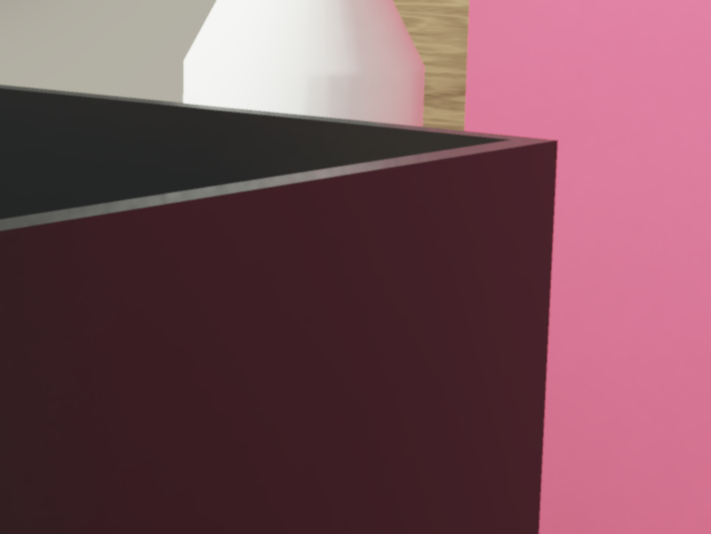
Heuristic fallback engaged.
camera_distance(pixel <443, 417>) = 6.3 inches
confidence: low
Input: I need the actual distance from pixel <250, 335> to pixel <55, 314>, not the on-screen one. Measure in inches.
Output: 2.7 inches
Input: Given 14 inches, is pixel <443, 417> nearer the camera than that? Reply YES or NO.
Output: NO
